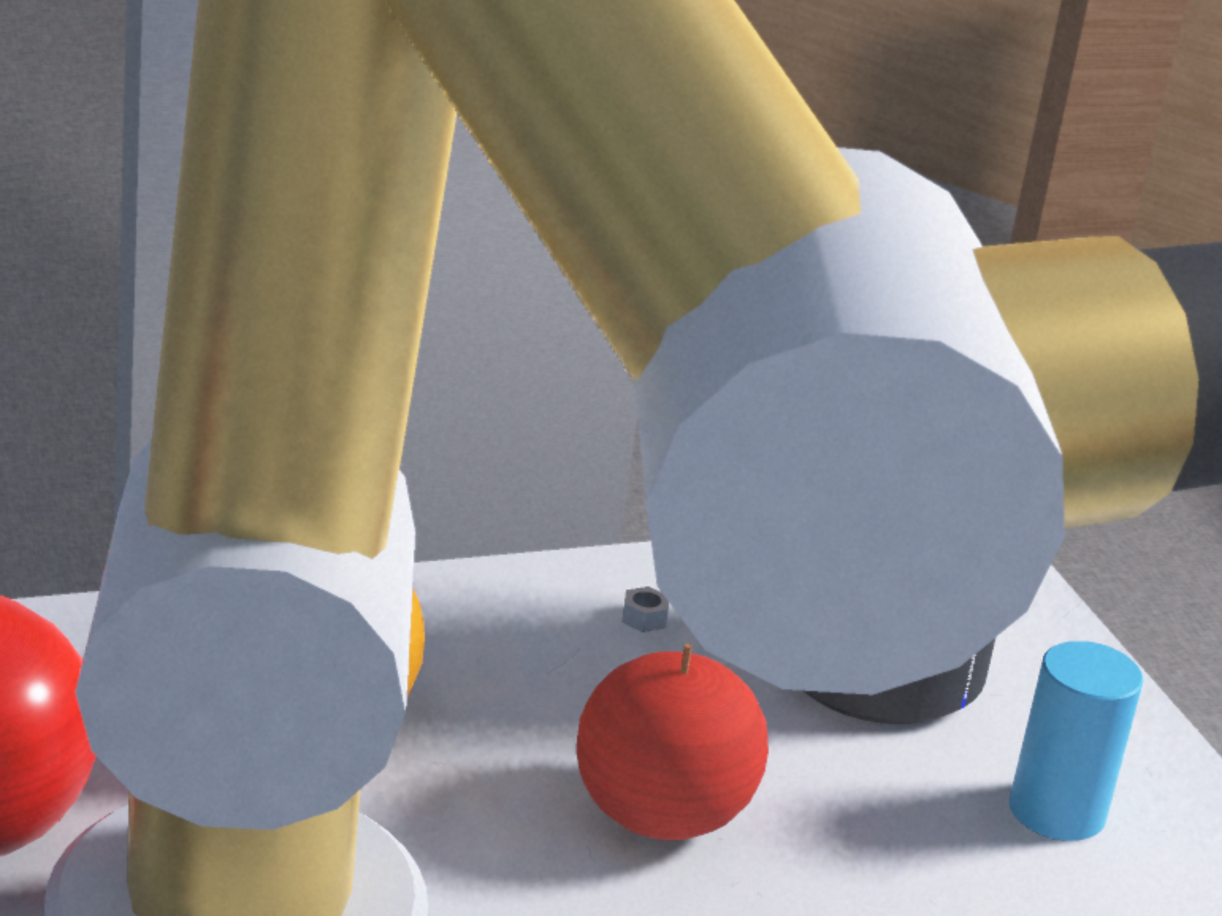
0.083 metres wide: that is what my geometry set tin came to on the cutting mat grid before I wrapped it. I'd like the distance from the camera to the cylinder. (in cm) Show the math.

Actual size ≈ 3.3 cm
Opposite edges: (1026, 728), (1123, 752)
Apparent size = √((1123 − 1026)² + (752 − 728)²) = 100 px
Focal length ≈ 2620 px
Depth = focal length × actual size ÷ apparent size = 2620 × 3.3 ÷ 100 = 86.5 cm
